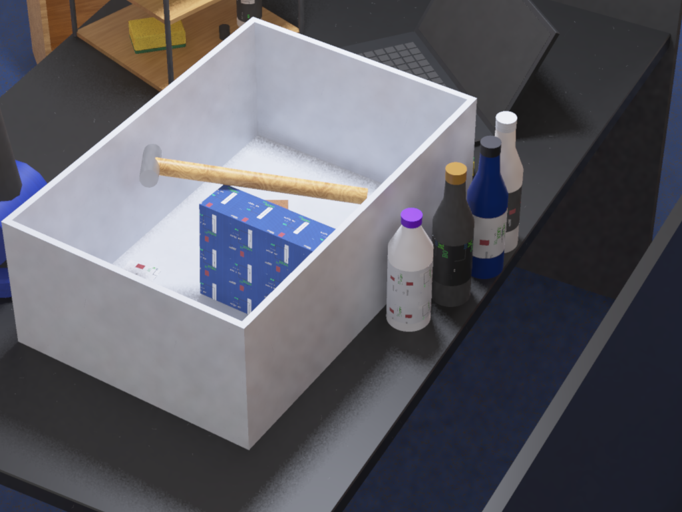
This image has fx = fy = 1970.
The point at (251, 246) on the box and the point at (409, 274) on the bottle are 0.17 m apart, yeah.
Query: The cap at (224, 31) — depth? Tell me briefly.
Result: 2.53 m.
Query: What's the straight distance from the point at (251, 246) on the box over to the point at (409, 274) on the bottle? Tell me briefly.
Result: From what you told me, 0.17 m.
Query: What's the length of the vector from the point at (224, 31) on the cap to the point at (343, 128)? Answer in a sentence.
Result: I get 0.31 m.
